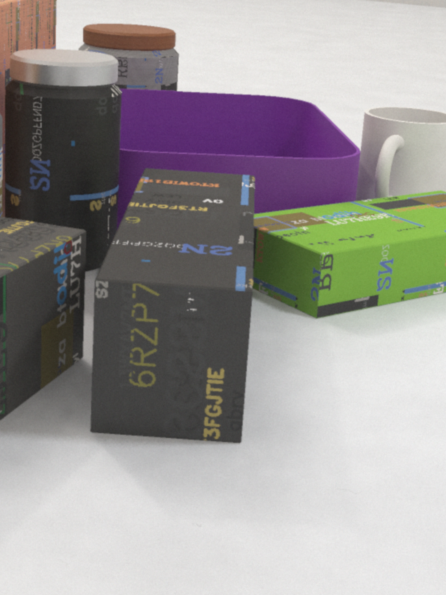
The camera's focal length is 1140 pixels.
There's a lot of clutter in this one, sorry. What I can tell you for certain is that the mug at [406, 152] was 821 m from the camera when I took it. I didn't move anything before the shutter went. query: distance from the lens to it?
I think there's been a mix-up: it looks like 821 millimeters, not 821 m.
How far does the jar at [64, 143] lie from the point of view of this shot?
659 millimeters
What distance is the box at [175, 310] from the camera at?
467 millimeters
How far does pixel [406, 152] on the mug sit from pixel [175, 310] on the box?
401 millimeters
